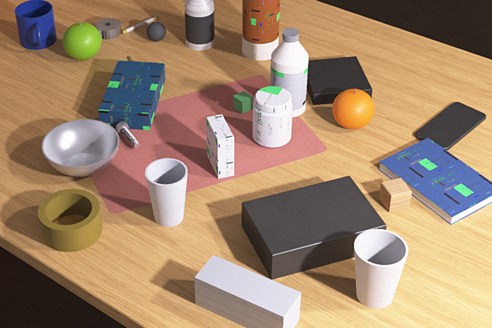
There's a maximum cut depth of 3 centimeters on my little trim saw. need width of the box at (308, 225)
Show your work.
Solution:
Distance from the camera ≈ 143.8 cm
Edges: (303, 187), (324, 265)
Size in the image = sqrt((324 - 303)^2 + (265 - 187)^2) = 81 px
Focal length ≈ 910 px
Actual size = distance from the camera * size in the image / focal length = 143.8 * 81 / 910 = 12.8 cm
